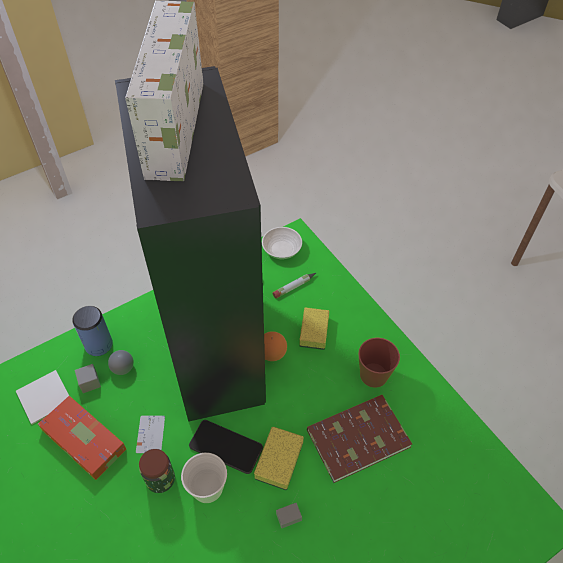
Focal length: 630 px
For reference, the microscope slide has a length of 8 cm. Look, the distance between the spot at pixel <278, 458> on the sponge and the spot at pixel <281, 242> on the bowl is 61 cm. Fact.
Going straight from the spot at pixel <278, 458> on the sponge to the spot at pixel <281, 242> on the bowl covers 61 cm.
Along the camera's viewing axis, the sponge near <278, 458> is 131 cm out.
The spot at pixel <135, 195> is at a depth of 92 cm.
